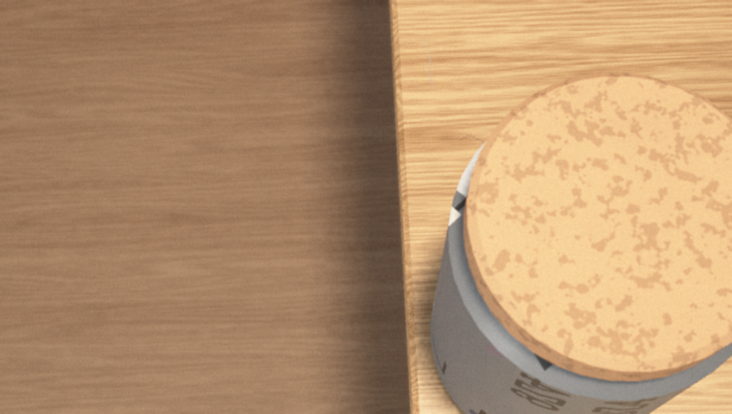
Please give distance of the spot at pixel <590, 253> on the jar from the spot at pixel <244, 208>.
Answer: ~845 mm.
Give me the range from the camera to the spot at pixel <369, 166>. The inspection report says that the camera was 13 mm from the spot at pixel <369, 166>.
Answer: About 1073 mm, going by the photo. Is 13 mm a typo?
